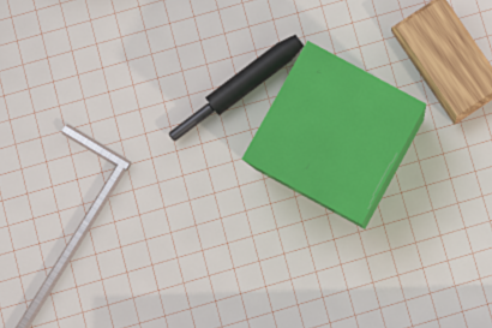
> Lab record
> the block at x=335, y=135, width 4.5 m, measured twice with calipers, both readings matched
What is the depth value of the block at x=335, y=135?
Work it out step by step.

4.5 m can't be right, so I'll go by the picture.
Physical span ≈ 4.5 cm
Opposite edges: (274, 101), (397, 167)
Span in the image = √((397 - 274)² + (167 - 101)²) = 140 px
Focal length ≈ 1300 px
Depth = focal length · physical span / span in the image = 1300 · 4.5 / 140 = 41.8 cm
